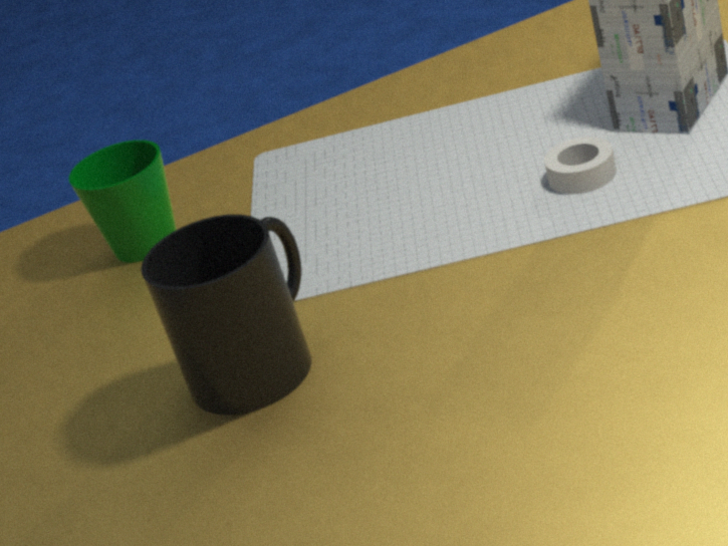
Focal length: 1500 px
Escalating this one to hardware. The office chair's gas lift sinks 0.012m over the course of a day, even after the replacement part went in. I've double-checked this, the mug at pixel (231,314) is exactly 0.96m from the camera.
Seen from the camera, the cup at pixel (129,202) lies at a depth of 1.174m.
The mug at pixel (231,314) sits 0.96m from the camera.
